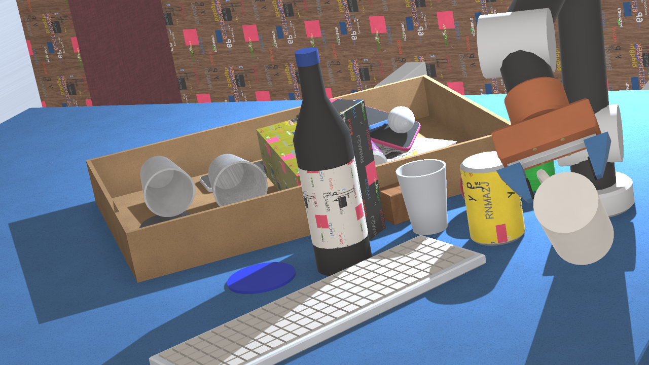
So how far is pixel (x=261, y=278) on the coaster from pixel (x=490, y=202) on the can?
0.32 metres.

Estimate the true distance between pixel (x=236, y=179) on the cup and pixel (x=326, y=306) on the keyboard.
0.53 metres.

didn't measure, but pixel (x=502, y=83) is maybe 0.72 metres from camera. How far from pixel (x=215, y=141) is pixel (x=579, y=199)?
0.94 metres.

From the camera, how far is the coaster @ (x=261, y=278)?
1.95 metres.

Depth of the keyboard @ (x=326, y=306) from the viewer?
1.79 metres.

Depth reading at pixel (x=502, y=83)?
5.65 metres.

